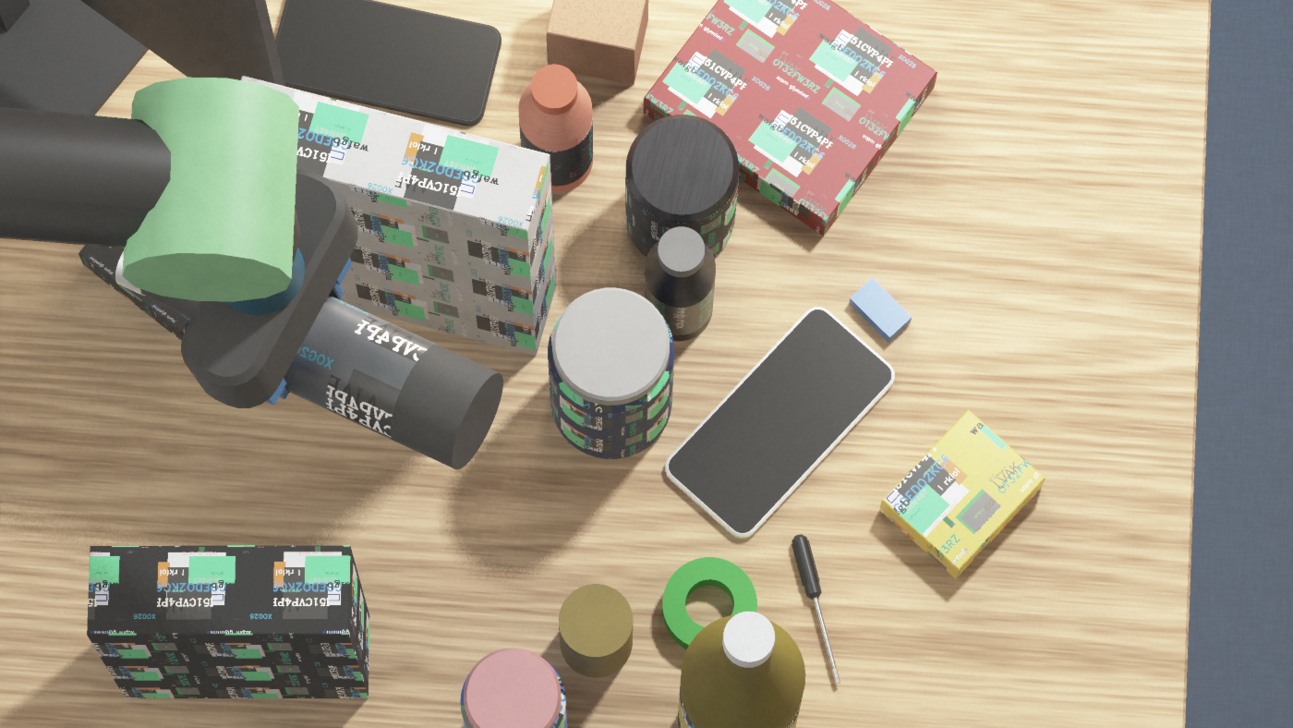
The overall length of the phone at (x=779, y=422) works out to 0.5 feet.
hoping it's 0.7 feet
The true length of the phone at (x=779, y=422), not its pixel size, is 0.5 feet.
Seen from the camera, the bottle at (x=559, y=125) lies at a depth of 8.7 feet.
